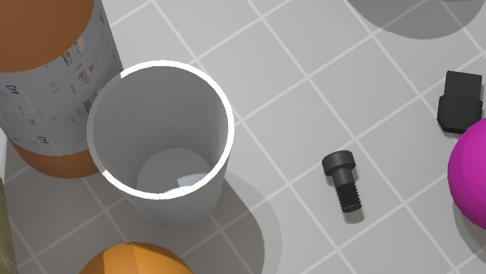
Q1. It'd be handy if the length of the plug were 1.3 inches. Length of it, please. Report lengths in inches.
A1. Roughly 1.5 inches at its longest.

